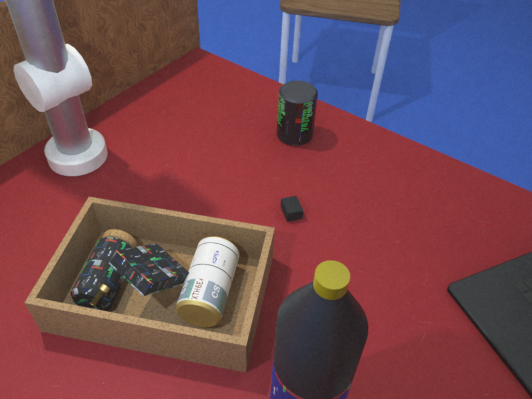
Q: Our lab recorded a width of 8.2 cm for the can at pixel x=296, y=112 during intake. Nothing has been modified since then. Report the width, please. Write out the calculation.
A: Actual size ≈ 8.2 cm (your figure)
Answer: 8.2 cm
